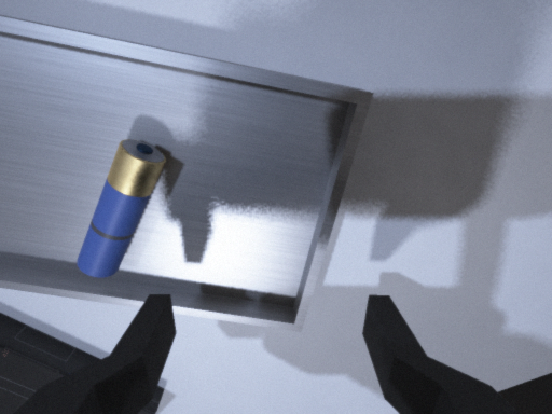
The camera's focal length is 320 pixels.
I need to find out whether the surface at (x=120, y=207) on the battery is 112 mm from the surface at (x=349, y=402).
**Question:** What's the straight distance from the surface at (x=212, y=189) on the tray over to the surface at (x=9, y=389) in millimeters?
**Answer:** Roughly 138 mm

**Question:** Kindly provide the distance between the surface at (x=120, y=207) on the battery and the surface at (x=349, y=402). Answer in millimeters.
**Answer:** Roughly 151 mm

